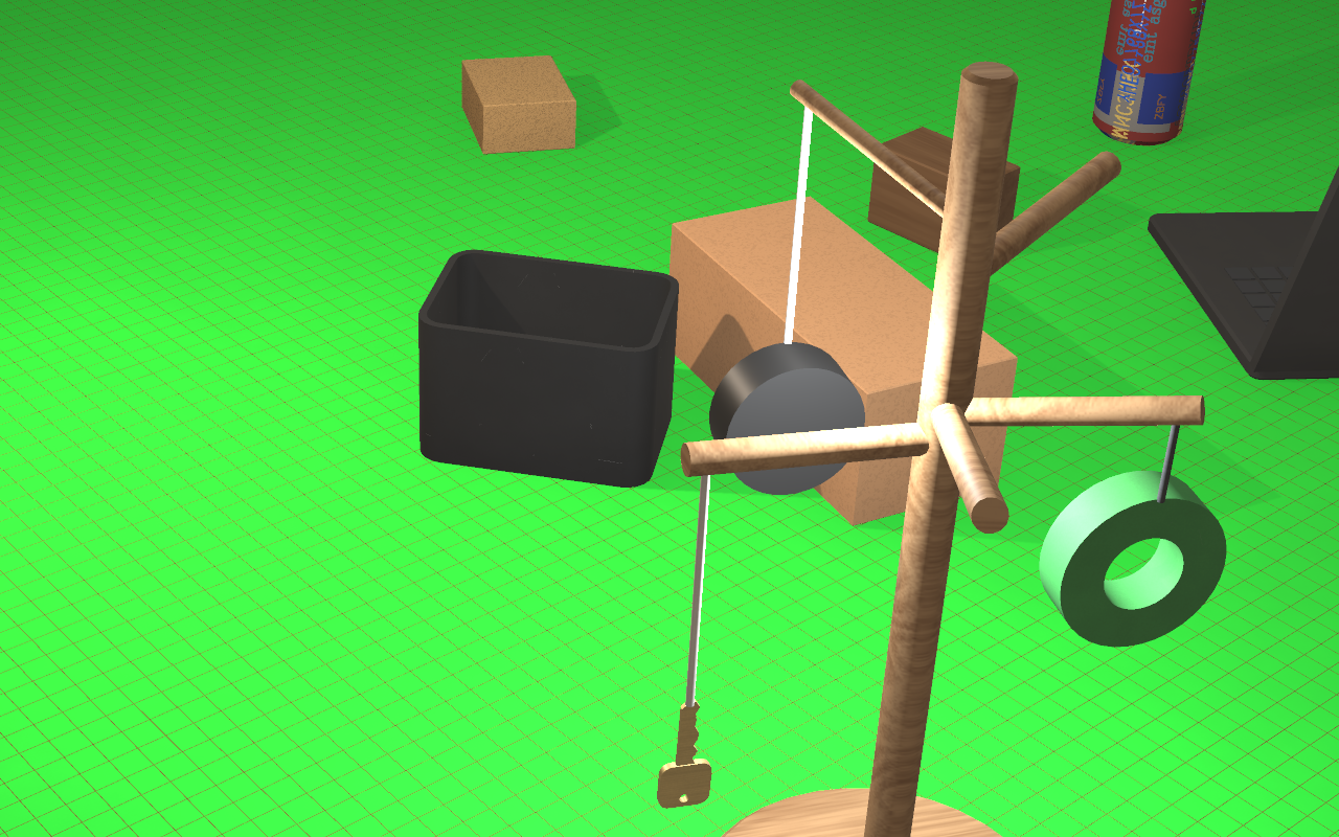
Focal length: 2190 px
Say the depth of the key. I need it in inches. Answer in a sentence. Measured from the camera, the key is 34 inches away.
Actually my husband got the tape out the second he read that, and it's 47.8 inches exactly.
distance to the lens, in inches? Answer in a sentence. Seen from the camera, the key lies at a depth of 47.8 inches.
